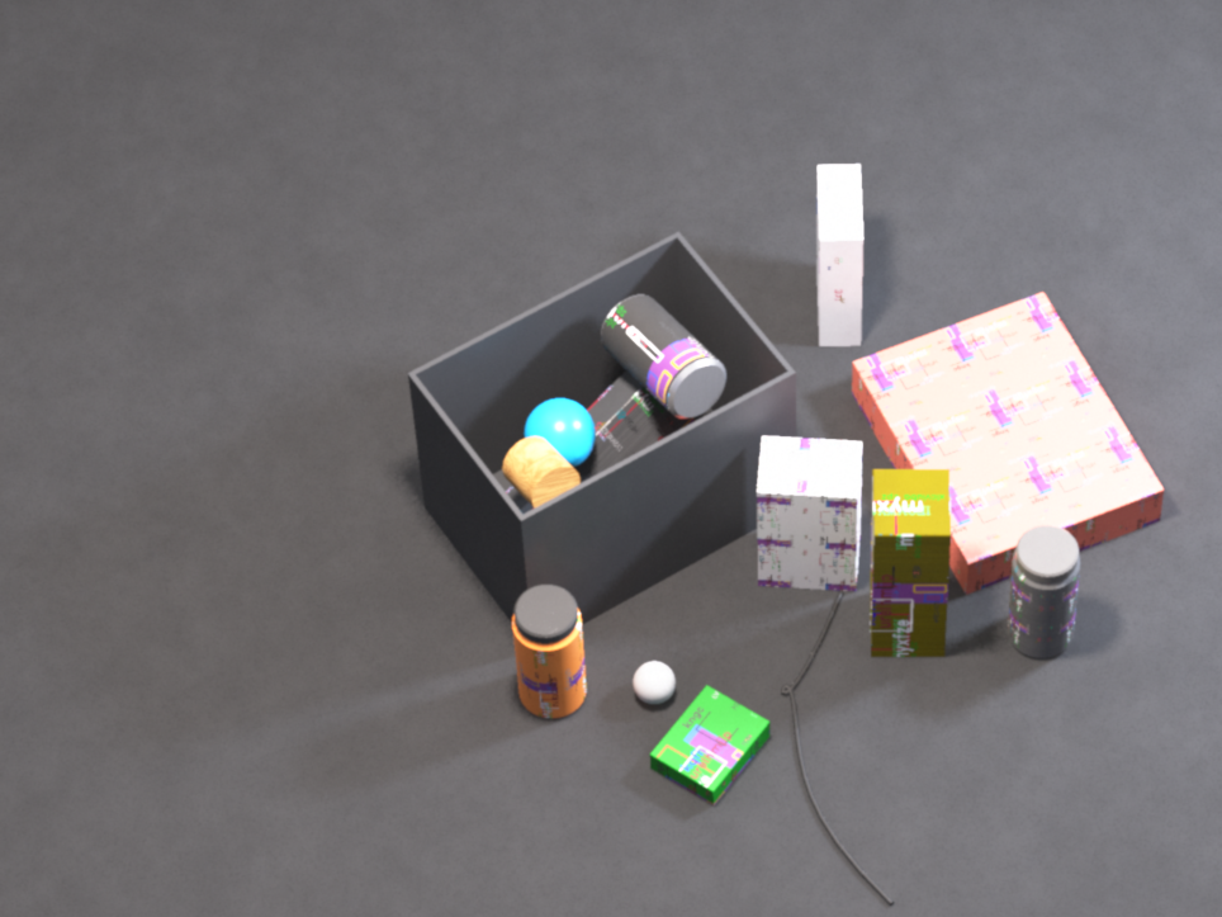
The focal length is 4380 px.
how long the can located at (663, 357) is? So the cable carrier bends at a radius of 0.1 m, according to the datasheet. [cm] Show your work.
Depth ≈ 410.9 cm
Edges: (613, 308), (712, 404)
Size in pixels = √((712 − 613)² + (404 − 308)²) = 138 px
Real size = depth × size in pixels / focal length = 410.9 × 138 / 4380 = 12.9 cm
